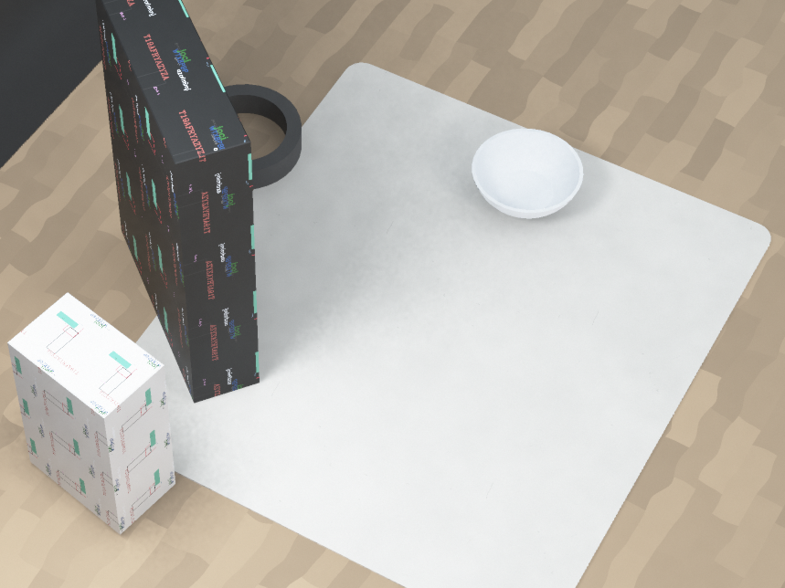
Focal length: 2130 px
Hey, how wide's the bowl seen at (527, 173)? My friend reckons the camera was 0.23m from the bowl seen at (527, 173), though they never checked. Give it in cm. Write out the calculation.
Distance ≈ 179.9 cm
Edge pixels: (472, 173), (582, 173)
Span in the image = 582 − 472 = 110 px
True span = distance × span in the image ÷ focal length = 179.9 × 110 ÷ 2130 = 9.3 cm
